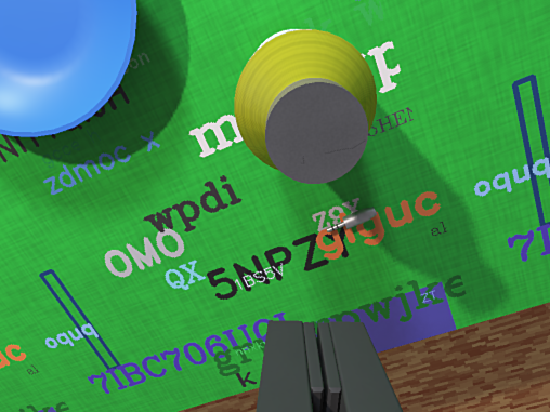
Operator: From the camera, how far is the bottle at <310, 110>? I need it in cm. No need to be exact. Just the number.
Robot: 13
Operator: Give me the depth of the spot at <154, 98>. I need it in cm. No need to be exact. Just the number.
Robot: 29
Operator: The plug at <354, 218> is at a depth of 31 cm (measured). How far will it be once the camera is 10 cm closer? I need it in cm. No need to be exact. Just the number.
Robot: 21
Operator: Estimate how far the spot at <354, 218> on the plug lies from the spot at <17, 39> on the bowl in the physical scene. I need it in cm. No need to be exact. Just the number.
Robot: 25
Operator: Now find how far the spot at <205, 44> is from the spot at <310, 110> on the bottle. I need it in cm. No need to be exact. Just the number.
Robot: 18
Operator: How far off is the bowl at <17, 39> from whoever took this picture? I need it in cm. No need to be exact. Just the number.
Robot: 27
